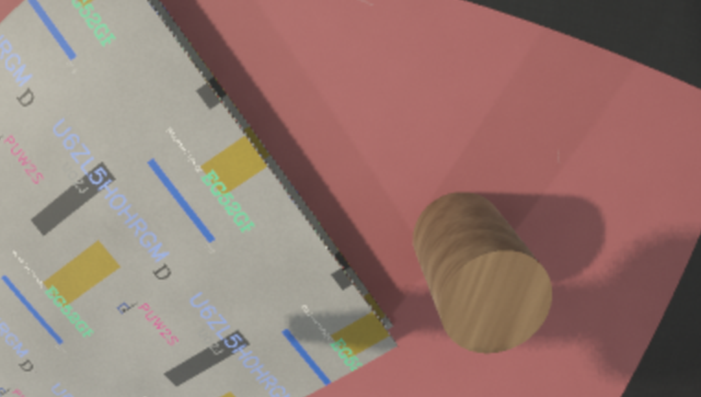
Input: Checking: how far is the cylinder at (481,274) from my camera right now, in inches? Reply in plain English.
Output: It's about 5.3 inches away.
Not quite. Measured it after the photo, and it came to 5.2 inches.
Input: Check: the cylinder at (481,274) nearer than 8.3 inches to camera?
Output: Yep
